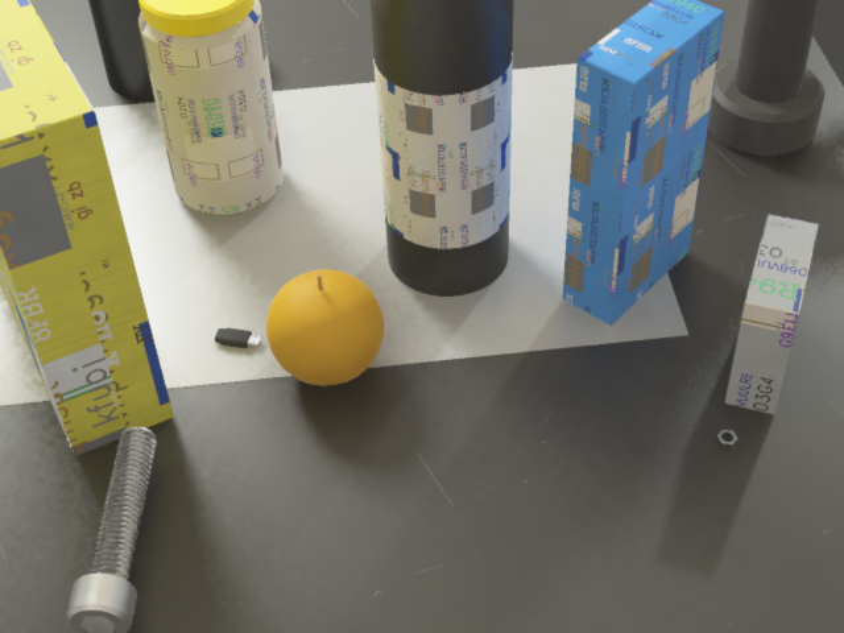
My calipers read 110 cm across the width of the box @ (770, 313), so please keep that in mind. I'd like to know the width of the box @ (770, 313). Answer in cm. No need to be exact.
110 cm can't be right. It looks like about 3 cm.
